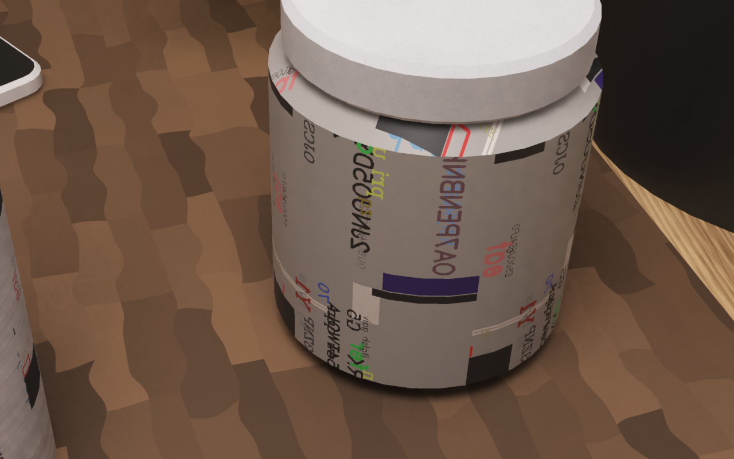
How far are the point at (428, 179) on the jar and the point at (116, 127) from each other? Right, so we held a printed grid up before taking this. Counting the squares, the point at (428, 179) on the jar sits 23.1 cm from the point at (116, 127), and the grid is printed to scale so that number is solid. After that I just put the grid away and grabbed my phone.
No need to estimate: it's 23.1 cm.

